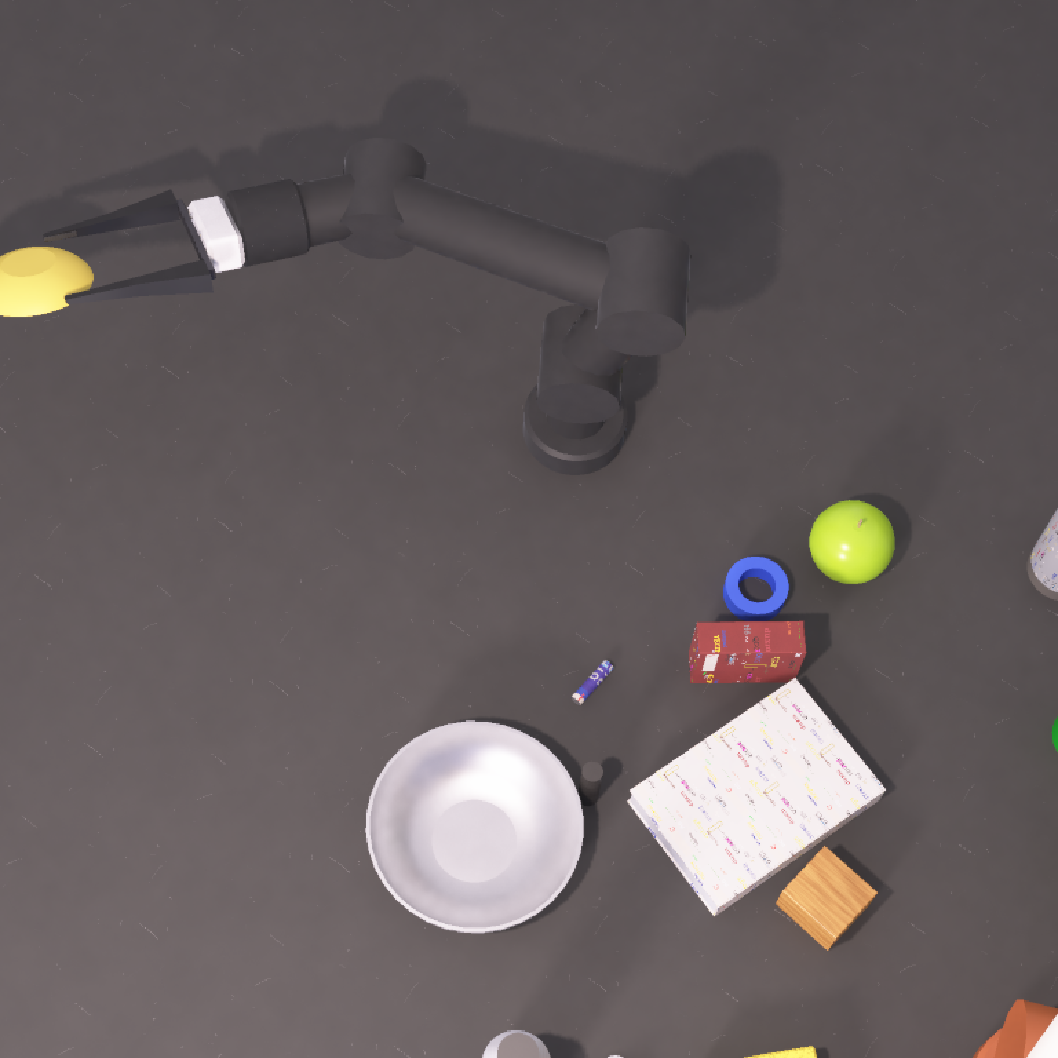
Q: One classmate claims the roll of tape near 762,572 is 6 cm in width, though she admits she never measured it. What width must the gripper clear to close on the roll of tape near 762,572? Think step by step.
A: Distance from the camera ≈ 176.1 cm
Edges: (723, 588), (787, 588)
Size in the image = 787 - 723 = 64 px
Focal length ≈ 2060 px
True size = distance from the camera · size in the image / focal length = 176.1 · 64 / 2060 = 5.5 cm
